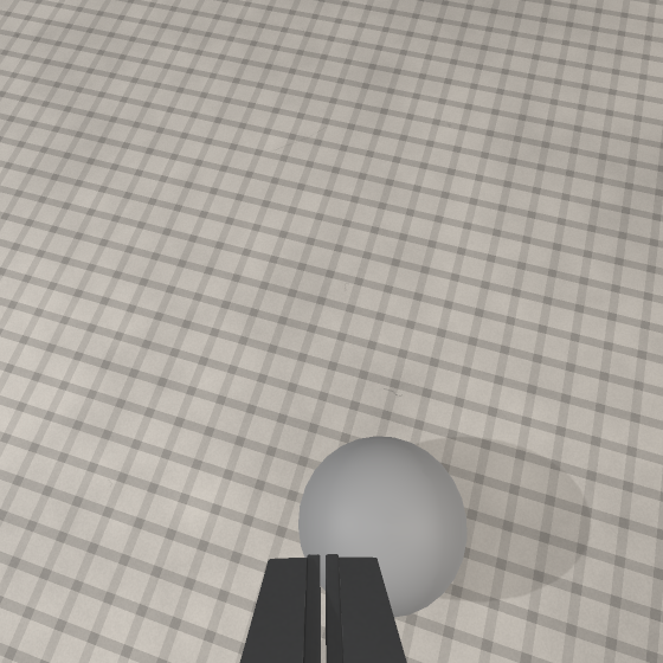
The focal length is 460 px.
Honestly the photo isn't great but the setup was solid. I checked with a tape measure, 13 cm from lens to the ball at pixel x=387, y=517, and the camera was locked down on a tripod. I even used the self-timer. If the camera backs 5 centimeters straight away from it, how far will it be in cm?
18 centimeters.
